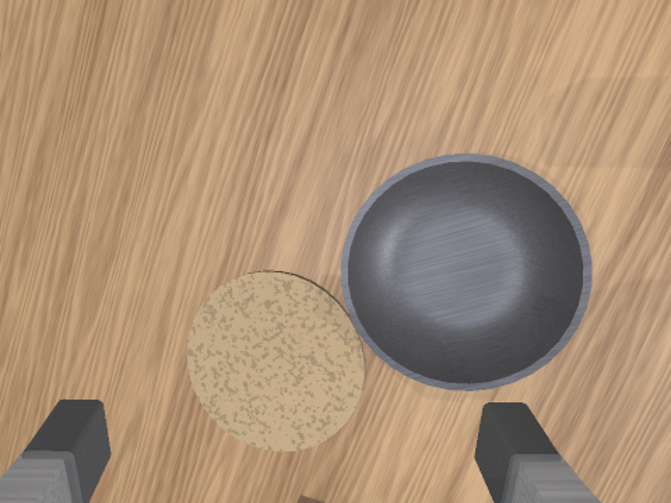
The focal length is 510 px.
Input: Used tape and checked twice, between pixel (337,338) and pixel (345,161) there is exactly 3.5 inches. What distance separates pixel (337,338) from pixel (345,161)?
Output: 3.5 inches
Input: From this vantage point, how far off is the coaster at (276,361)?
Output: 10.4 inches
